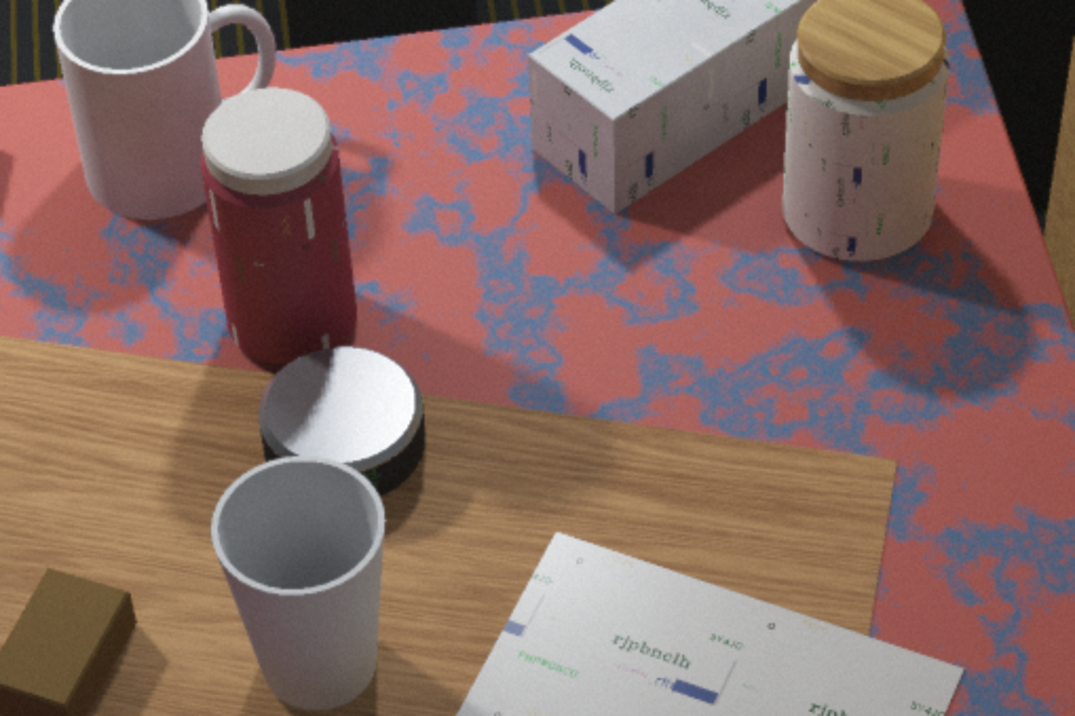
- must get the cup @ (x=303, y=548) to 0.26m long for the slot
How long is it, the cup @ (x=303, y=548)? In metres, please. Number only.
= 0.13
